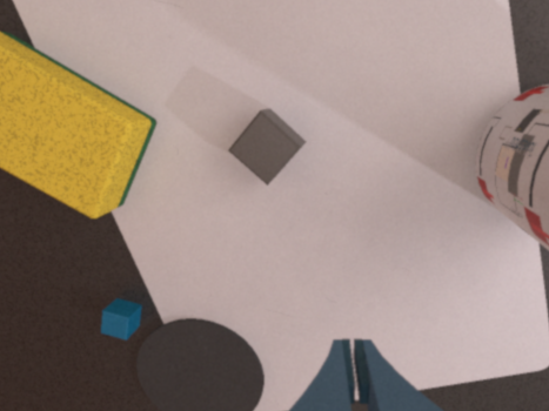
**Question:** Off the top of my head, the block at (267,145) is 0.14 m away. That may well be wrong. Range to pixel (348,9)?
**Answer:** around 0.196 m

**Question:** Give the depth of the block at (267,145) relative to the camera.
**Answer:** around 0.196 m

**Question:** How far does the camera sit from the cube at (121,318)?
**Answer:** around 0.257 m

